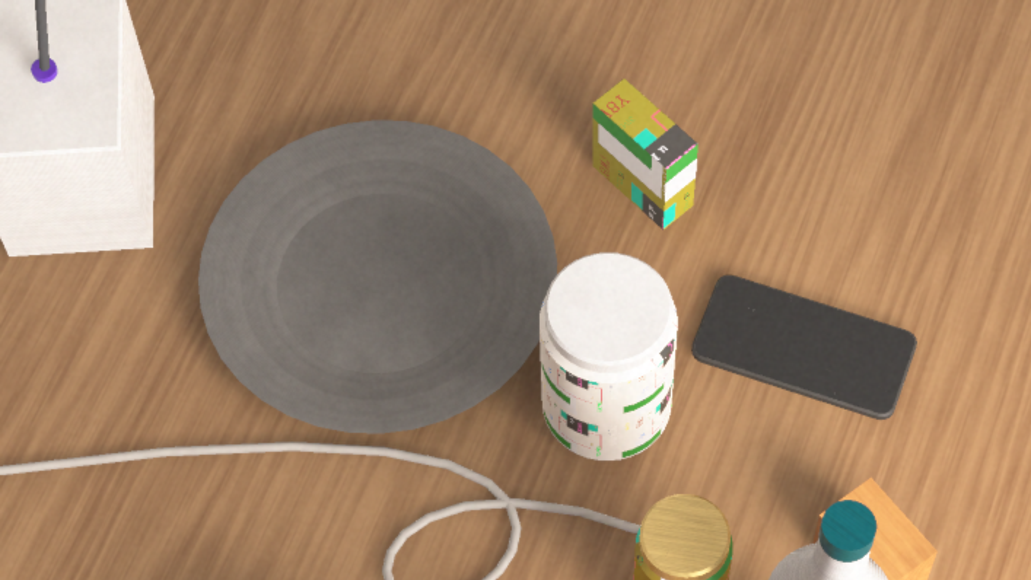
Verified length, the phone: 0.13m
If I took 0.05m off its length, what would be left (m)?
0.08m.
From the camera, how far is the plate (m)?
~1.47m.
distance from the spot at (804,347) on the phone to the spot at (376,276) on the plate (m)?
~0.27m.
